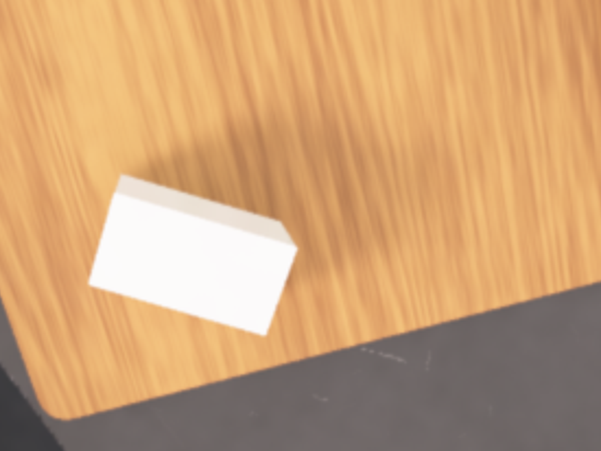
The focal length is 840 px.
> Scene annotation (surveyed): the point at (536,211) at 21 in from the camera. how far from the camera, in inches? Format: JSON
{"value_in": 21}
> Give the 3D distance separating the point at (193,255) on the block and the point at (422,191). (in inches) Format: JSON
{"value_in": 6}
